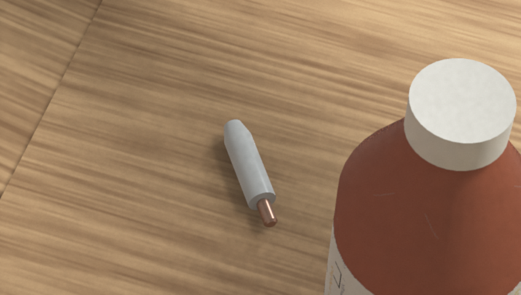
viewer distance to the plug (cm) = 61.8
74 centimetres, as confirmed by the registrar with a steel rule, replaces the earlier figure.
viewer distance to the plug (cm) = 74
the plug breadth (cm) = 1.3
